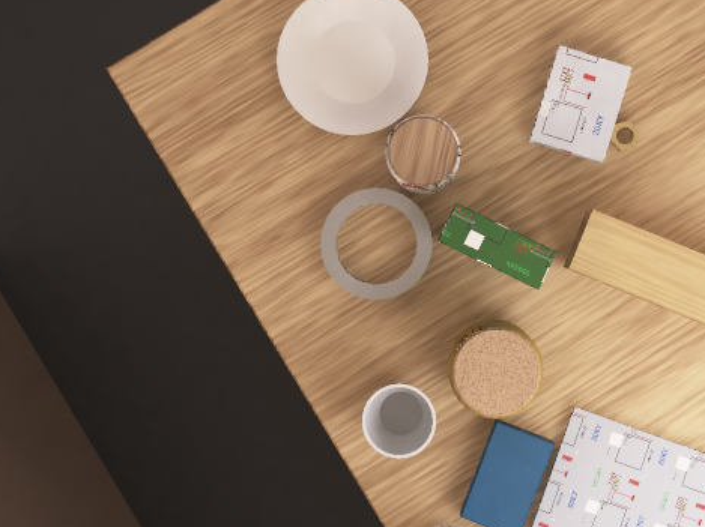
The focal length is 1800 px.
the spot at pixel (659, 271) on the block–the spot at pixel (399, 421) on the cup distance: 0.29m
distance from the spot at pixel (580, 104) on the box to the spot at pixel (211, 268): 0.83m
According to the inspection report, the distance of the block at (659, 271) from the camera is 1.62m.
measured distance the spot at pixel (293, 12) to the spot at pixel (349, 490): 0.87m
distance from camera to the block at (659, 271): 1.62m
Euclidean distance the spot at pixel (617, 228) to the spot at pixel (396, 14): 0.29m
